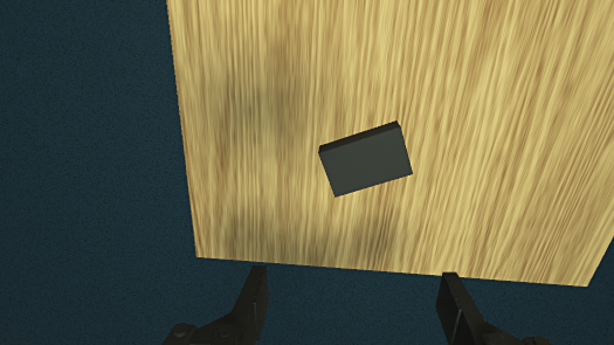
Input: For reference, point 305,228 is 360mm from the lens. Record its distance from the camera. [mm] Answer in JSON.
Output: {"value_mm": 360}
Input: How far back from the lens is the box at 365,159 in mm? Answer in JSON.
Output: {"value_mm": 300}
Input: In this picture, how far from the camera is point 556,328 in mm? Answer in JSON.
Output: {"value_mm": 1307}
